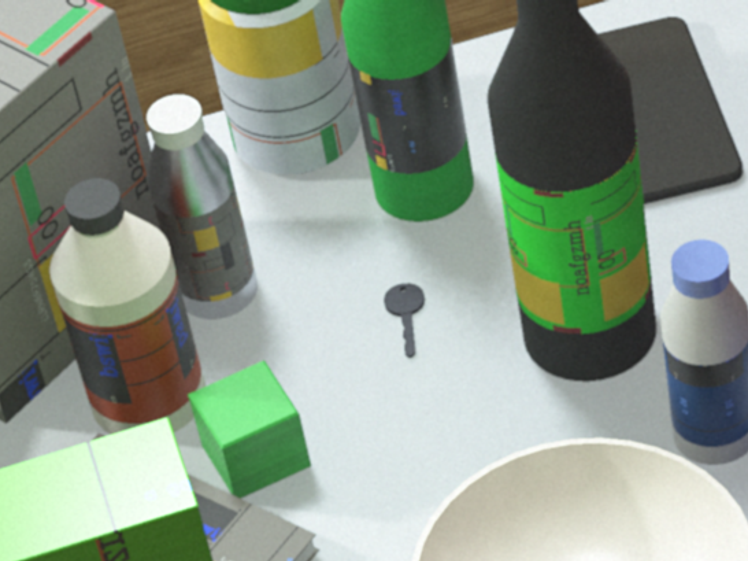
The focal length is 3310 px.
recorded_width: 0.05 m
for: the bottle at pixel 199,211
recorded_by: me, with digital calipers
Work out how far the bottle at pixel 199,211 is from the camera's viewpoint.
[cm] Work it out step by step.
True size ~ 5.0 cm (given)
Edge pixels: (157, 216), (237, 197)
Apparent size = sqrt((237 - 157)**2 + (216 - 197)**2) = 82 px
Distance = focal length * true size / apparent size = 3310 * 5.0 / 82 = 201.8 cm
